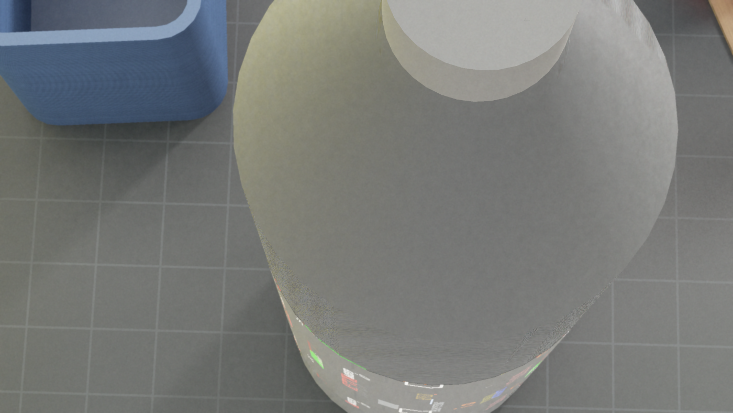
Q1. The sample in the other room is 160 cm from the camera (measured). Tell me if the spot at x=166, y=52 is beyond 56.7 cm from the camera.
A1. No.

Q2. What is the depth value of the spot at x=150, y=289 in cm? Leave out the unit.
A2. 53.2

